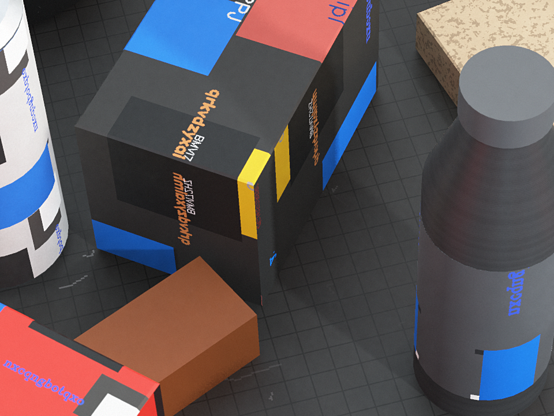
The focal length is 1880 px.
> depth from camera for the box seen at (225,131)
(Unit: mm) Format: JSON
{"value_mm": 664}
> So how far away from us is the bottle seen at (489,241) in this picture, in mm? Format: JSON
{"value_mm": 590}
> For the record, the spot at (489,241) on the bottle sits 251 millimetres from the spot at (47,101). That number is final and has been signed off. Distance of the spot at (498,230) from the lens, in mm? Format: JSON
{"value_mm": 587}
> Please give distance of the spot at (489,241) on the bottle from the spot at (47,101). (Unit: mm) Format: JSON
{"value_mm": 251}
